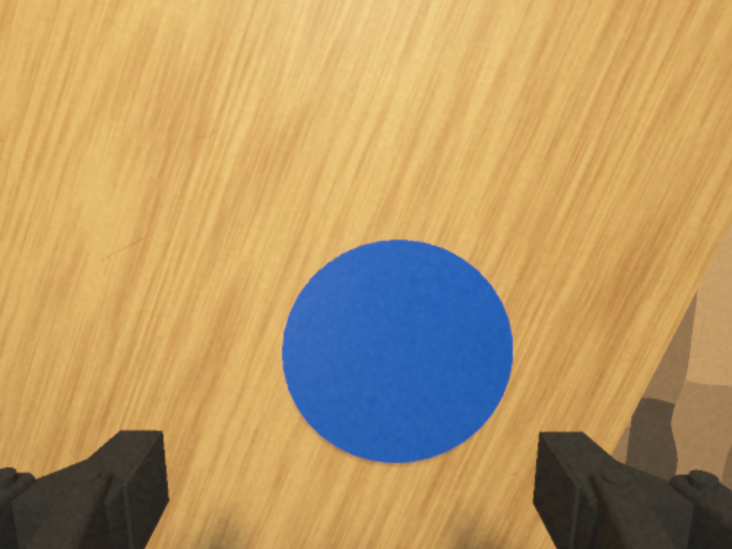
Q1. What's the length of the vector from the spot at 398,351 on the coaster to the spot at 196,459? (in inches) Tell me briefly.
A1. roughly 4.1 inches

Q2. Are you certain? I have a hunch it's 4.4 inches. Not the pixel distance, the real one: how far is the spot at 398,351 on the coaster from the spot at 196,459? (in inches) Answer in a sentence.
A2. The distance is about 4.1 inches.

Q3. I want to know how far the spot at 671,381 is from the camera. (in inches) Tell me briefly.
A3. Somewhere near 9.8 inches.

